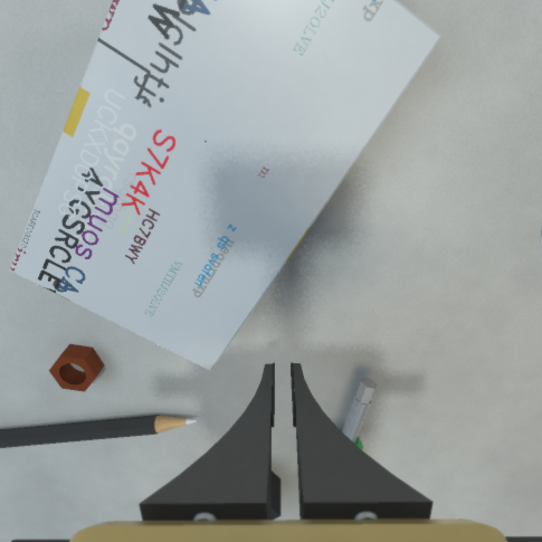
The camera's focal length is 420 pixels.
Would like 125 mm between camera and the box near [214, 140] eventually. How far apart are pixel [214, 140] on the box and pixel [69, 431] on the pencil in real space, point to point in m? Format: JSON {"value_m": 0.171}
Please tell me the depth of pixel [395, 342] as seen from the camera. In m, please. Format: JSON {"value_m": 0.196}
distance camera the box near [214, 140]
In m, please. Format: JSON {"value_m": 0.135}
